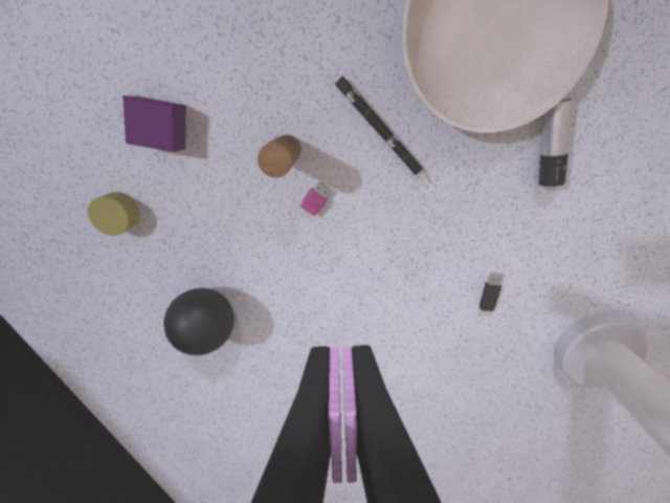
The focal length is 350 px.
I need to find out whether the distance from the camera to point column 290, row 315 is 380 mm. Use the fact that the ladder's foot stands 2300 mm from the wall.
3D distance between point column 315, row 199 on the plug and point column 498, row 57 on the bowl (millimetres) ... 191
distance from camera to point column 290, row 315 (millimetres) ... 387
